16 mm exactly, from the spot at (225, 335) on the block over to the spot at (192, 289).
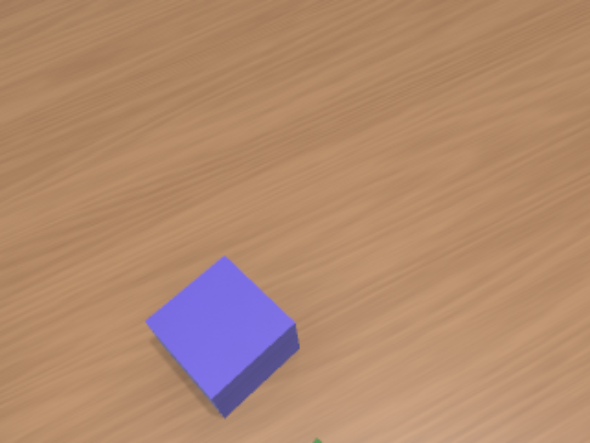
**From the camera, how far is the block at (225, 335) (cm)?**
about 13.9 cm

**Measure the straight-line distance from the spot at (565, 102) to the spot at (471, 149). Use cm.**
about 3.7 cm

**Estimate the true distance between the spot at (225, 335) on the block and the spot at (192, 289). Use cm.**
1.6 cm

